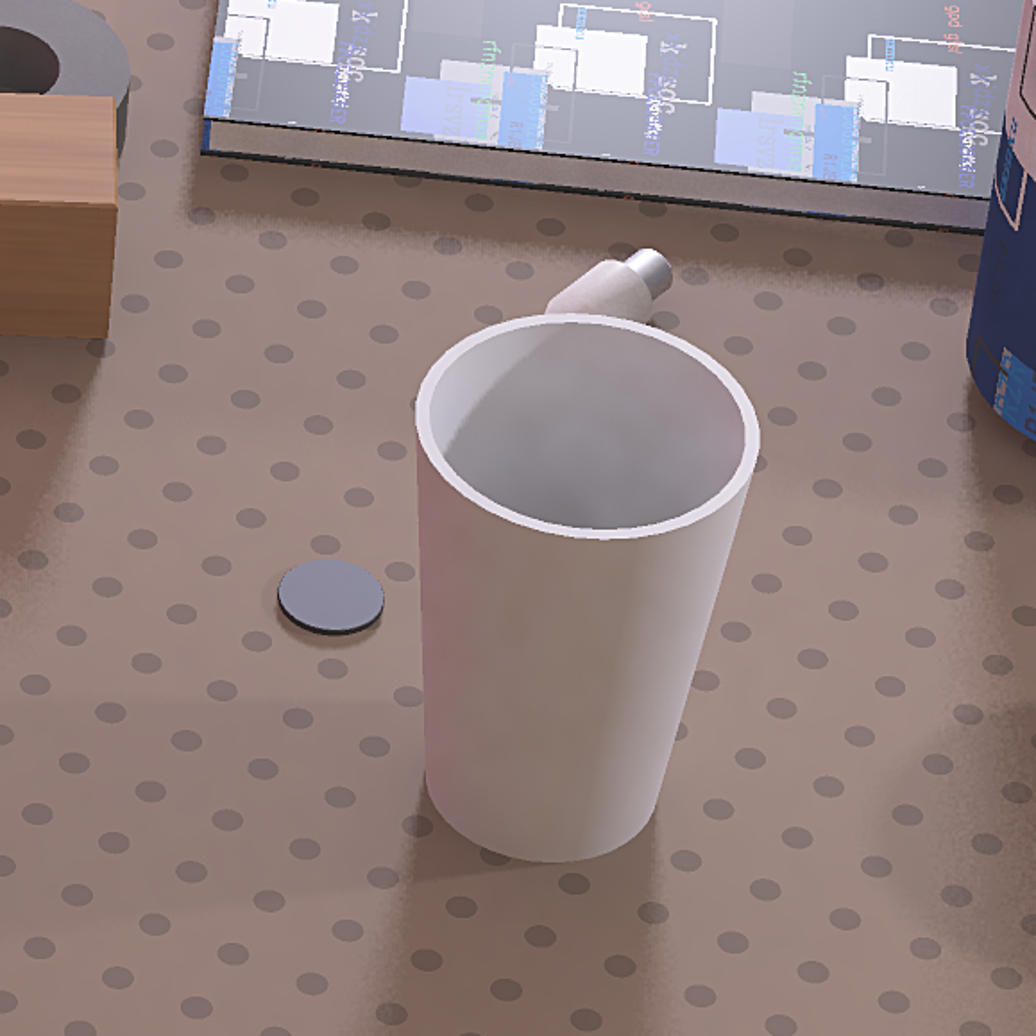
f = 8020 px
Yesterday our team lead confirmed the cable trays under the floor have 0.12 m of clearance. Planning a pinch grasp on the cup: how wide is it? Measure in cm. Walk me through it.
Depth ~ 173.4 cm
Edge pixels: (419, 544), (706, 628)
Size in the image = sqrt((706 - 419)**2 + (628 - 544)**2) = 299 px
Actual size = depth * size in the image / focal length = 173.4 * 299 / 8020 = 6.5 cm
